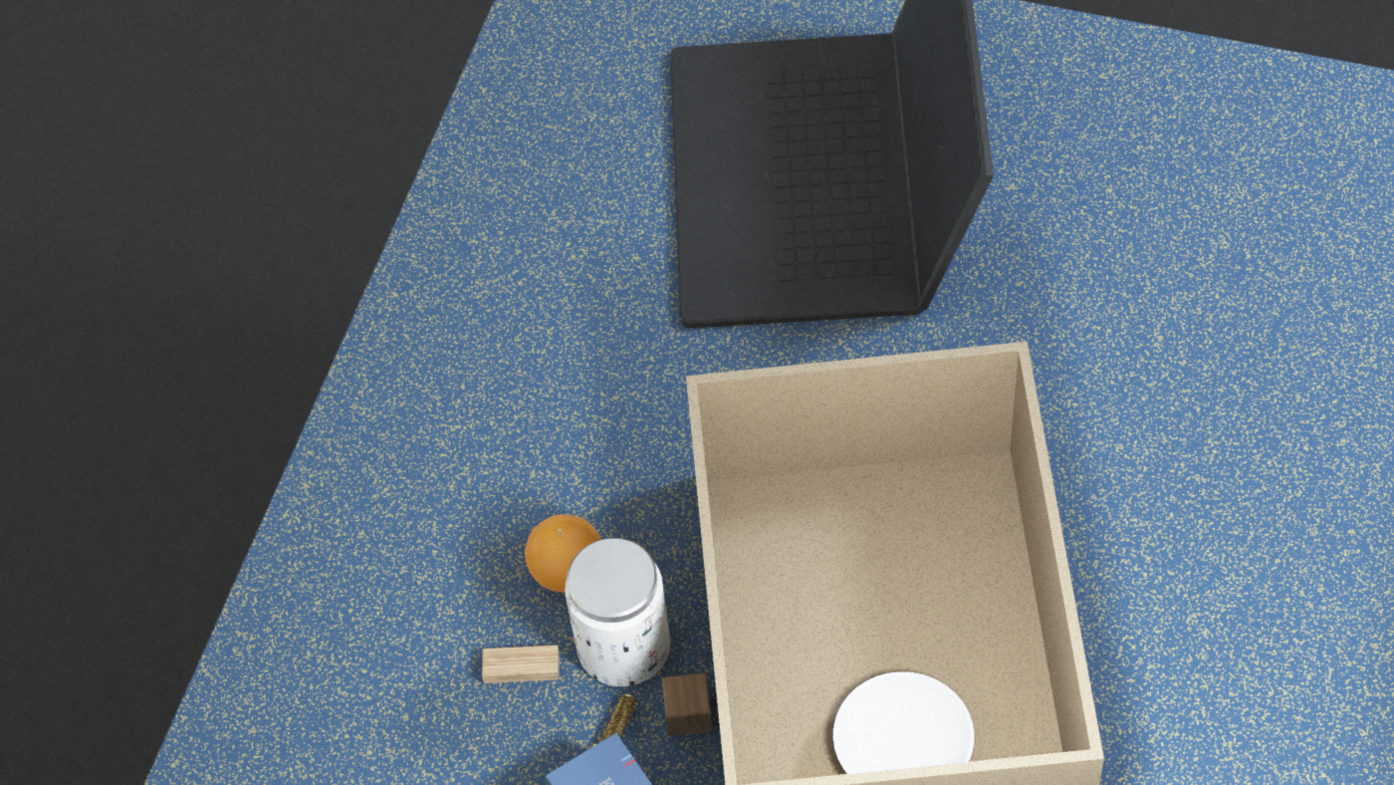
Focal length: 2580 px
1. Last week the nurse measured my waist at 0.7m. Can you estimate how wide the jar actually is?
I'd put it at 0.08m.
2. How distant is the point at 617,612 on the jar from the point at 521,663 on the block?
About 0.15m, straight-line.
